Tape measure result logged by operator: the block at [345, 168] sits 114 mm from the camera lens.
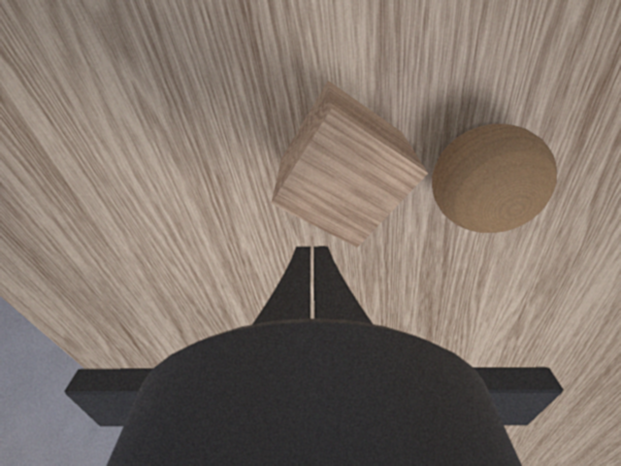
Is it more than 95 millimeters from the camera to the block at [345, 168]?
yes
